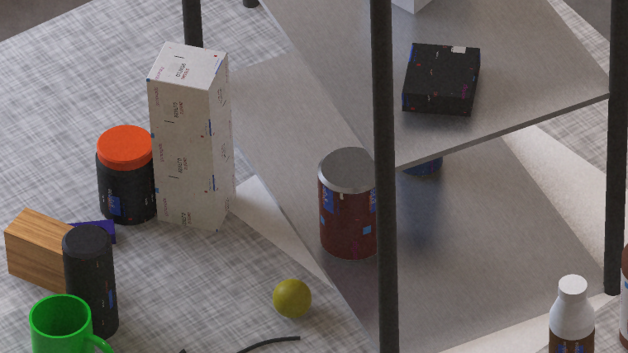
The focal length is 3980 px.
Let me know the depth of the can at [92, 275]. 423 cm
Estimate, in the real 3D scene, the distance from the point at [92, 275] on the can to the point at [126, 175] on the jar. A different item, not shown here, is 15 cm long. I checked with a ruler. 18 cm
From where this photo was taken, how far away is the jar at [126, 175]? 438 cm
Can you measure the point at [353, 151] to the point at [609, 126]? 32 cm
